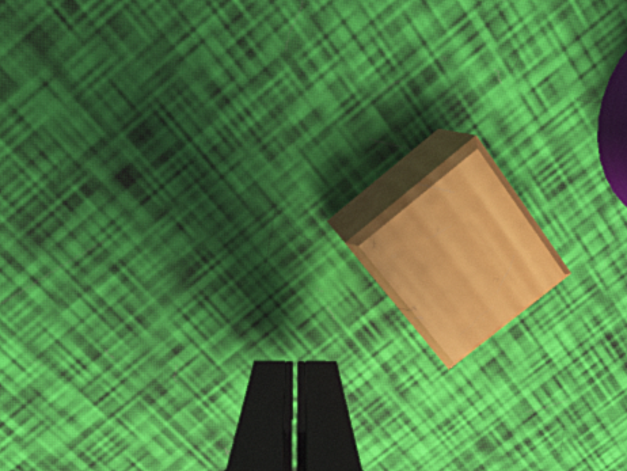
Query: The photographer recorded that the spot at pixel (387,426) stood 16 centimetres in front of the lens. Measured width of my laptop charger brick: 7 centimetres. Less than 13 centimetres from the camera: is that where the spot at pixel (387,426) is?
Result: No.
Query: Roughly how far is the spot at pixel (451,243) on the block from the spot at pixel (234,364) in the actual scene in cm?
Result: 6 centimetres.
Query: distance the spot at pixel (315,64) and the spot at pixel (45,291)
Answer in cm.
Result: 8 centimetres.
